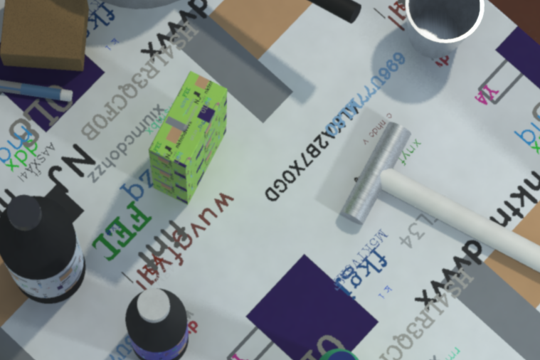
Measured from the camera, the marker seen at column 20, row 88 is 220 centimetres away.
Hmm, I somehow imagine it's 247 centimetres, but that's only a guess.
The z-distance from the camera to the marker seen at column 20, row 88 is 220 centimetres.
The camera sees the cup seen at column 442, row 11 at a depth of 223 centimetres.
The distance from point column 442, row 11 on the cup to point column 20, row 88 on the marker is 46 centimetres.
